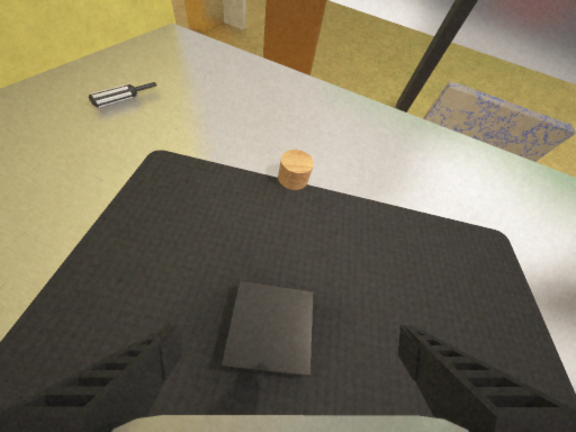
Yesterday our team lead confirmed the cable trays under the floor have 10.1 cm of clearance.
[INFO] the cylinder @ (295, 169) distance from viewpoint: 29.4 cm
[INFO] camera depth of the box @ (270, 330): 20 cm
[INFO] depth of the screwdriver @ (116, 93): 35.2 cm
